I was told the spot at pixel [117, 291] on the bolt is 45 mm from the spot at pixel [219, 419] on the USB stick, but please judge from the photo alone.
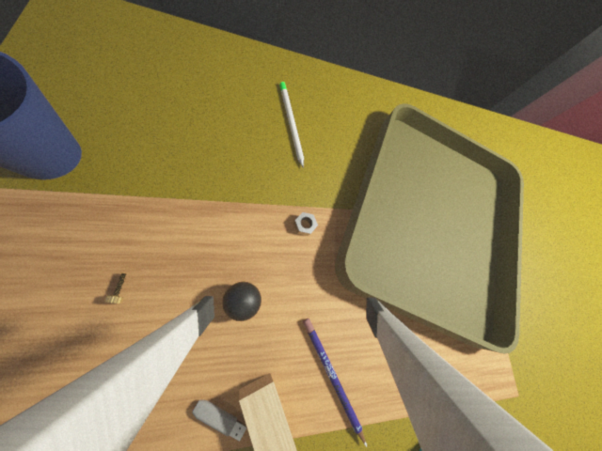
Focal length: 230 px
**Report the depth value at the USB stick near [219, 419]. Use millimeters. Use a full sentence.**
Along the camera's viewing axis, the USB stick near [219, 419] is 220 mm out.

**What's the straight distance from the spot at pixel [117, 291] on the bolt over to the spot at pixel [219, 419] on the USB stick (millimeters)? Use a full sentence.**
The 3D distance between the spot at pixel [117, 291] on the bolt and the spot at pixel [219, 419] on the USB stick comes to 158 mm.

